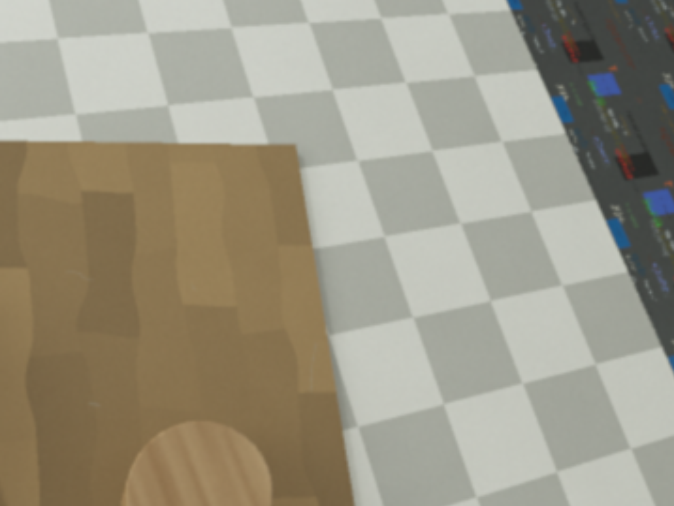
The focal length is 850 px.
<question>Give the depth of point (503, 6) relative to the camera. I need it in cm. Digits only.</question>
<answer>33.3</answer>
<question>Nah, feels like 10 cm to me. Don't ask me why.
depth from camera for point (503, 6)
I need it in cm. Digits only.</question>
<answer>33.3</answer>
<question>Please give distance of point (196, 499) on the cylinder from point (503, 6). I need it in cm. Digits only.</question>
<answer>22.6</answer>
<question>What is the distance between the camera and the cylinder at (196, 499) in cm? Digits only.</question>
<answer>19.8</answer>
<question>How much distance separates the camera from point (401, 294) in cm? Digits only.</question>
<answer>26.5</answer>
